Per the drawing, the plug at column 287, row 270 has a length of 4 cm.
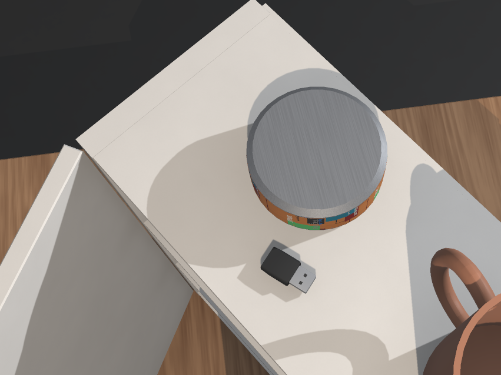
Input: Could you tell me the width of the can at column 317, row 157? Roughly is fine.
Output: 11 cm.
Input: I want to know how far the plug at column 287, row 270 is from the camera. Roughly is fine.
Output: 59 cm.
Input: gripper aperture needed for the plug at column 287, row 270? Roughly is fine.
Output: 2 cm.
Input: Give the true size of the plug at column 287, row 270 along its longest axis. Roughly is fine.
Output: 4 cm.
